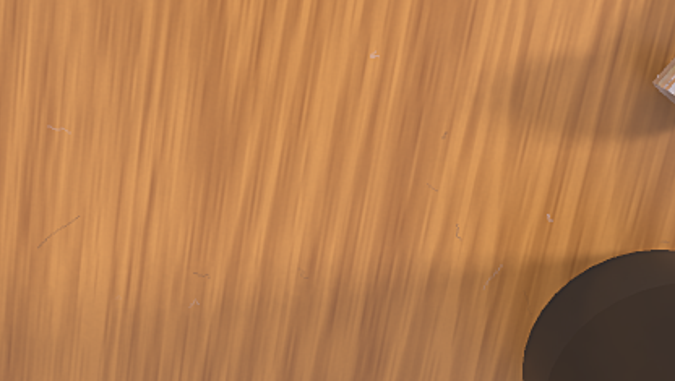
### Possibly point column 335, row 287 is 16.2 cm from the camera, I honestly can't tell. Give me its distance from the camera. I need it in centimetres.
17.8 cm.

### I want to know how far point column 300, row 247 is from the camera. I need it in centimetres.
17.5 cm.

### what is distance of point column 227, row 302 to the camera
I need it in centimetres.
17.8 cm.

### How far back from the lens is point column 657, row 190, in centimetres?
17.5 cm.

